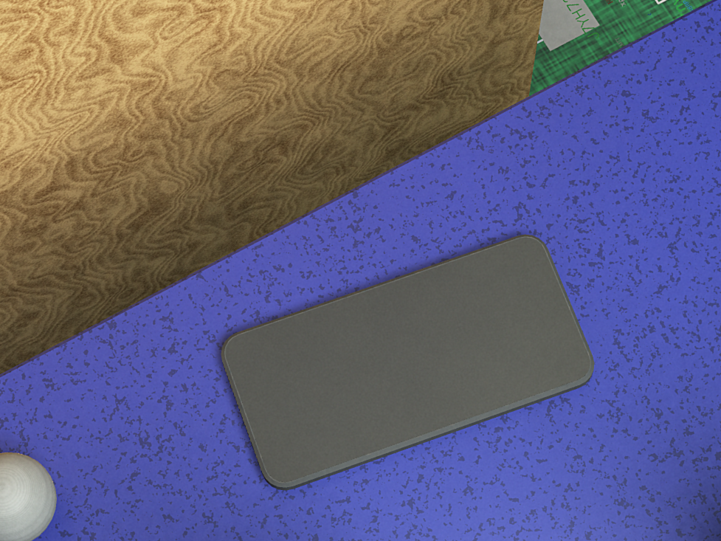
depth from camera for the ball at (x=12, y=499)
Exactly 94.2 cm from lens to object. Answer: 94.2 cm
